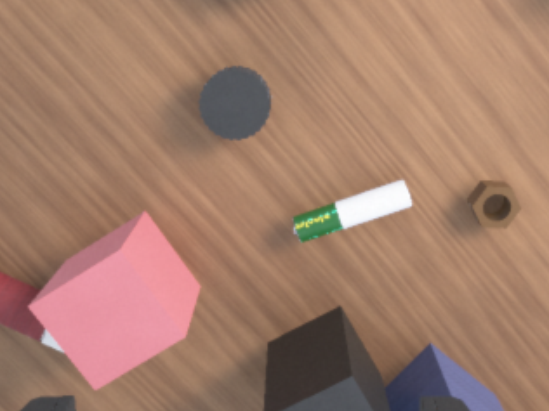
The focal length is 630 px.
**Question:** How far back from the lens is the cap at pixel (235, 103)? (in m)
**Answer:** 0.22 m

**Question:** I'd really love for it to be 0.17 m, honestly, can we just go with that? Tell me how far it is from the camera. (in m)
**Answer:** 0.22 m

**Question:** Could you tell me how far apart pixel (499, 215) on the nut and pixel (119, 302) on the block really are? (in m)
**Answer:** 0.142 m

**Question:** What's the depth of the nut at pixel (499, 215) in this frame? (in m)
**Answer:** 0.24 m

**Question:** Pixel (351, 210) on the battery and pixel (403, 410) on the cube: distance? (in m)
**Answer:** 0.08 m

